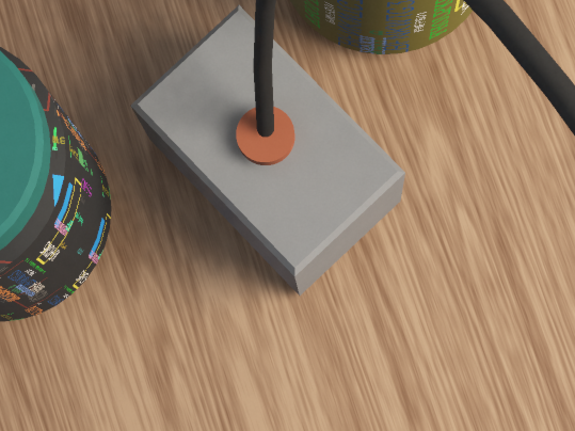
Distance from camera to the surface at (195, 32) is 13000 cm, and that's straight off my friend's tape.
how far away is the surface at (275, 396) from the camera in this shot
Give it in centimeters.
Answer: 54.2 cm.
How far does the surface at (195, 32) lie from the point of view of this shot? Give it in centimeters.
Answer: 13000 cm can't be right. It looks like about 57 cm.
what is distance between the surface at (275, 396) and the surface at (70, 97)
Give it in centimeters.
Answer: 14.3 cm.
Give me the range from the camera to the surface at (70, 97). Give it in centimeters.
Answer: 56.7 cm.
